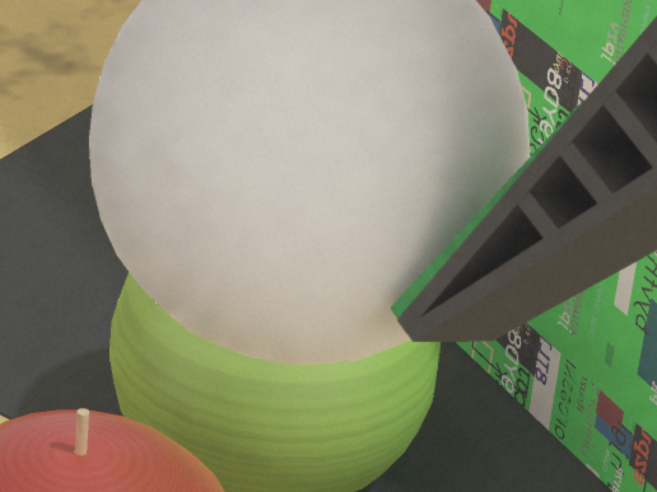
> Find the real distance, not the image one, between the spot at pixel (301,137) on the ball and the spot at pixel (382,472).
403 mm
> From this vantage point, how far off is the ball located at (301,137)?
380 mm
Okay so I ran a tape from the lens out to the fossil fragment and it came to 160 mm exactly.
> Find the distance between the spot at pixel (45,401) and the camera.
817 mm
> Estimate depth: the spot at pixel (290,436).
747 mm
